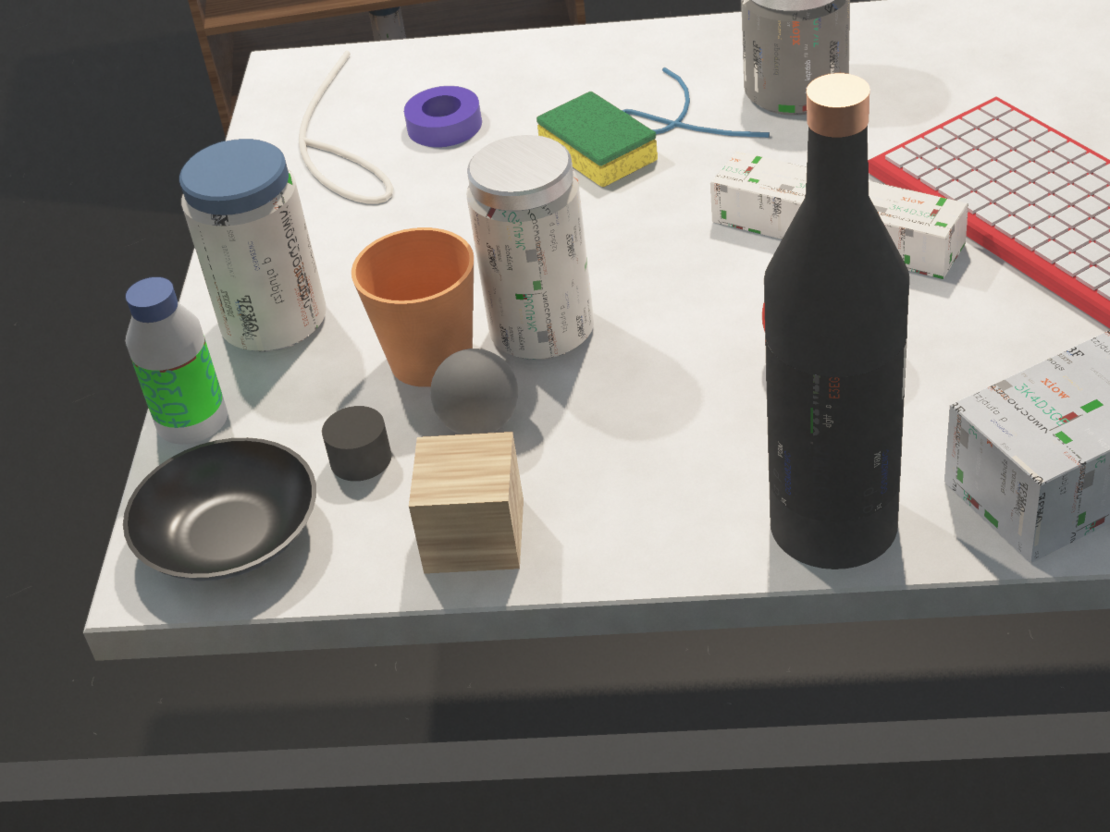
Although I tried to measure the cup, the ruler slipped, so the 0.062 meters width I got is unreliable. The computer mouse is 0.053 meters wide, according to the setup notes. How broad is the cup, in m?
0.073 meters
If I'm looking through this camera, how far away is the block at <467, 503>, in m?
0.989 meters
